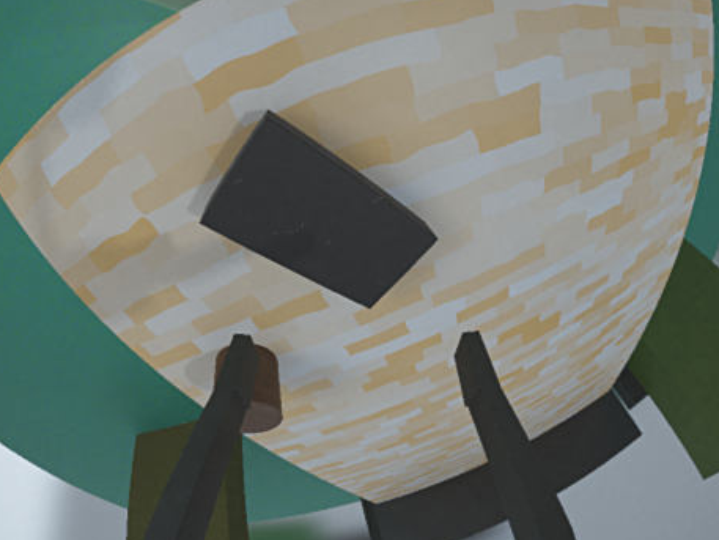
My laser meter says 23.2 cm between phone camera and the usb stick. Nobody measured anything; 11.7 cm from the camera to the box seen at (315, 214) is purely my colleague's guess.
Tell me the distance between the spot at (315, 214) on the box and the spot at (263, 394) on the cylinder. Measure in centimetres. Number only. 15.5
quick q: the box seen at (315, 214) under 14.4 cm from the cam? no
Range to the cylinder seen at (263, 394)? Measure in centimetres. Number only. 25
